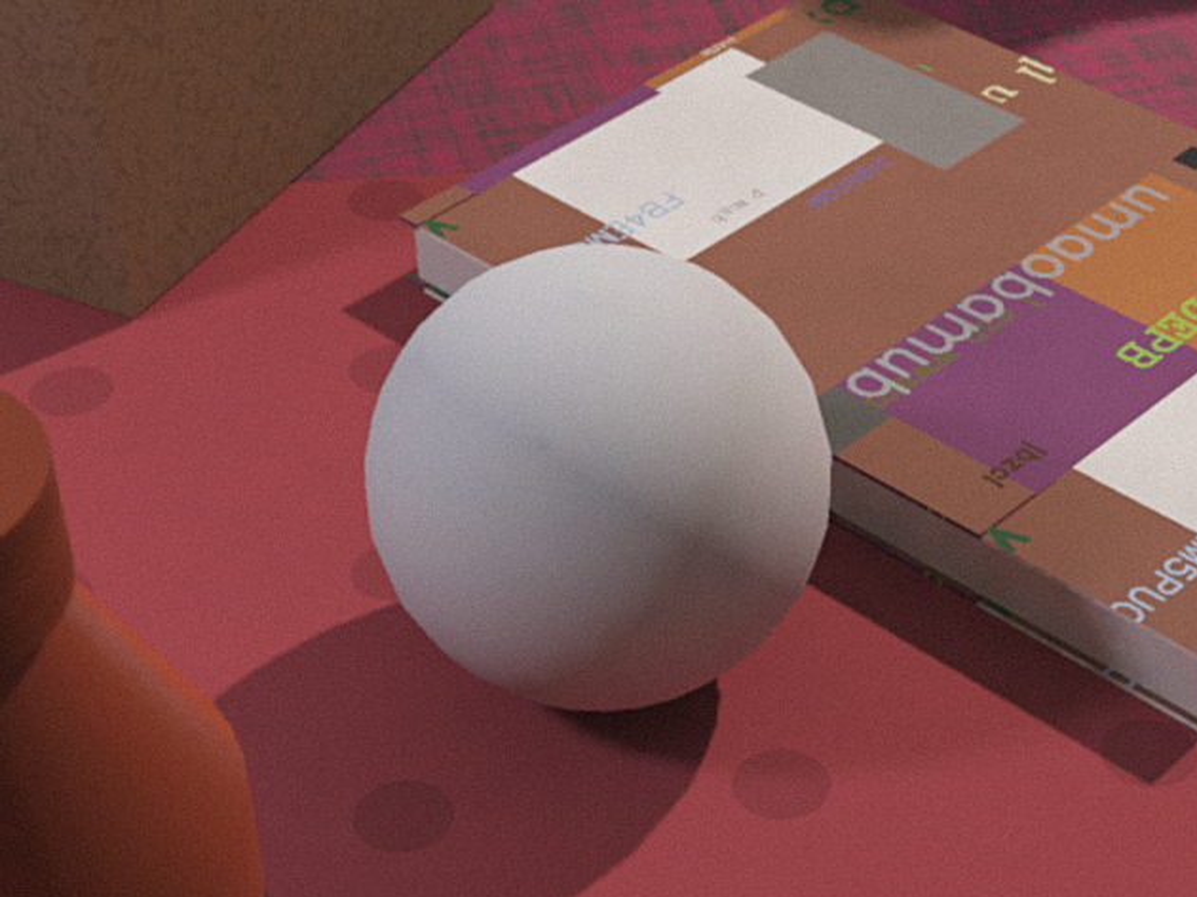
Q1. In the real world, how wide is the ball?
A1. 6 cm

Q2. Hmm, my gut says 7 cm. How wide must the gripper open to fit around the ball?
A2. 6 cm

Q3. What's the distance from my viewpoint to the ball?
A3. 35 cm

